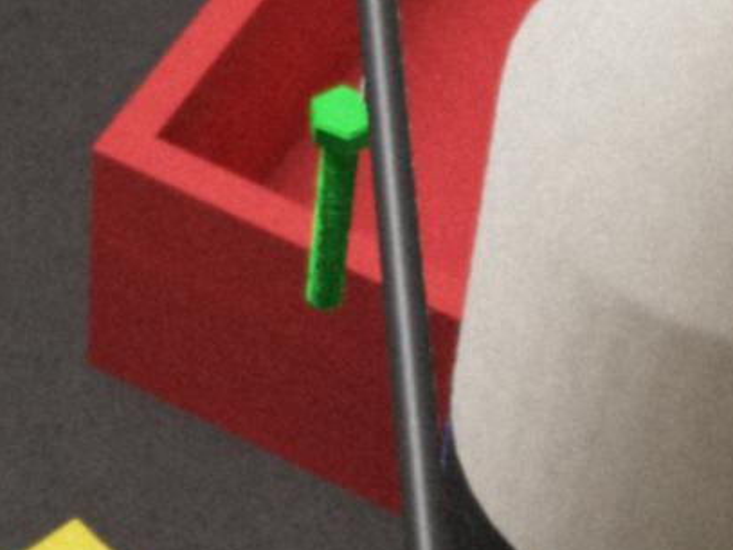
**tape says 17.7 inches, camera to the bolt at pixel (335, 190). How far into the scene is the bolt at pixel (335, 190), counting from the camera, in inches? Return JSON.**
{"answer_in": 17.7}

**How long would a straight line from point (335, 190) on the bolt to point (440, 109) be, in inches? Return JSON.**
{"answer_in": 15.5}

